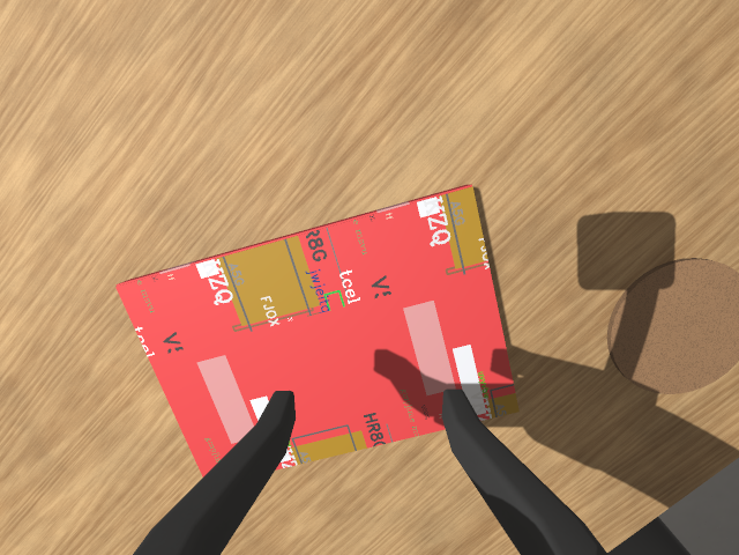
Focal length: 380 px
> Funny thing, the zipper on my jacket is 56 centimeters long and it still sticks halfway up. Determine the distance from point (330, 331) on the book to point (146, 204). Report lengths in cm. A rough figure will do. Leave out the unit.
13
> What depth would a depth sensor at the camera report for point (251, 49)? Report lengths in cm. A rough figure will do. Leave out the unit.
20
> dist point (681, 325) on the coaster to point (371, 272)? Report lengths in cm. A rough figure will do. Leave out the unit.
19
